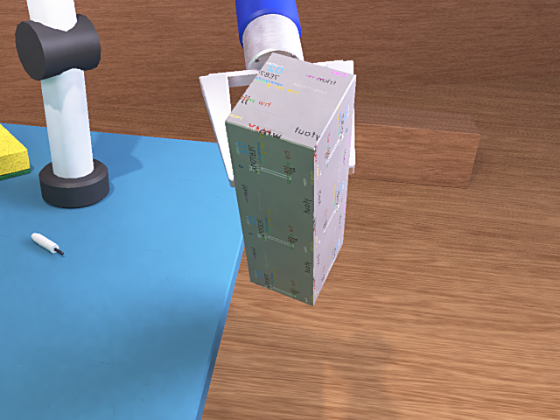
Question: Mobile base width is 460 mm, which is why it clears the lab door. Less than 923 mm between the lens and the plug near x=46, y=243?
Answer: yes

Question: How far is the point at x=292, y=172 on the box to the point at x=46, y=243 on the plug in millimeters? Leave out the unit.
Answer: 373

